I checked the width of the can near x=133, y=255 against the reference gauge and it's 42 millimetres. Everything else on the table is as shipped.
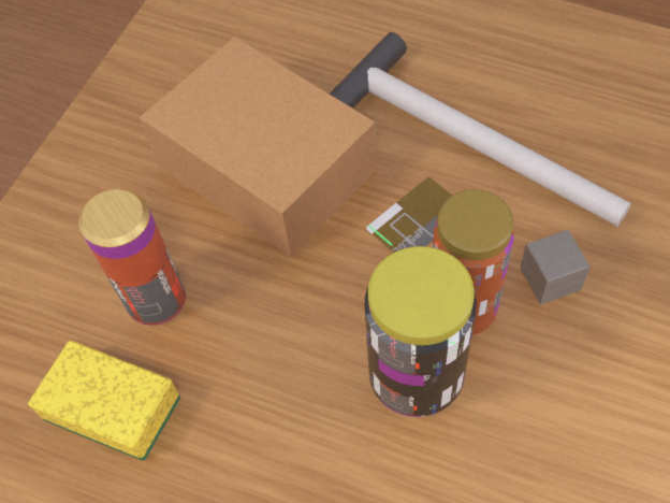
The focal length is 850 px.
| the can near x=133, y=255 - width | 42 millimetres |
